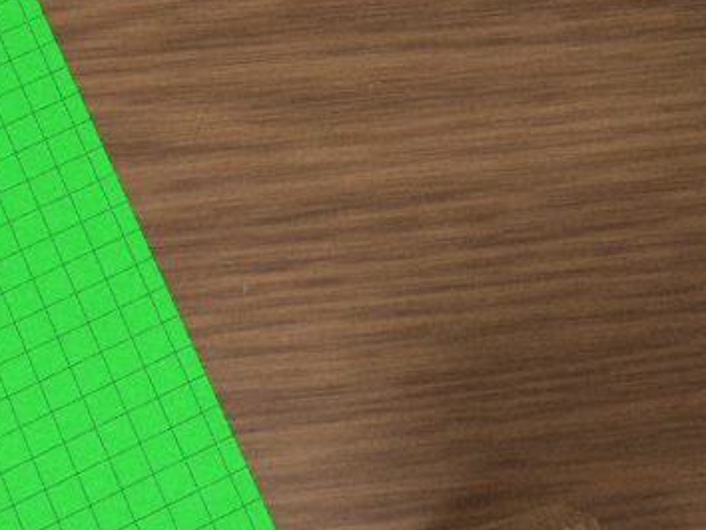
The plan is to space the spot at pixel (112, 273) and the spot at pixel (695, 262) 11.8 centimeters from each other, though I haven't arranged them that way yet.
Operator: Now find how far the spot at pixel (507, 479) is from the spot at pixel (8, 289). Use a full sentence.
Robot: The distance from the spot at pixel (8, 289) to the spot at pixel (507, 479) is 12.9 centimeters.
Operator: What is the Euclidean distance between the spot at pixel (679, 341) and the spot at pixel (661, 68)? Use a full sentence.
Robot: The direct distance between the spot at pixel (679, 341) and the spot at pixel (661, 68) works out to 7.1 centimeters.
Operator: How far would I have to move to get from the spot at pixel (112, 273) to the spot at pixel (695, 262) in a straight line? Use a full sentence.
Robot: From the spot at pixel (112, 273) to the spot at pixel (695, 262) it is 14.3 centimeters.
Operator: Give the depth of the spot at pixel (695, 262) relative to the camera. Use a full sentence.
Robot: The z-distance from the camera to the spot at pixel (695, 262) is 19.2 centimeters.
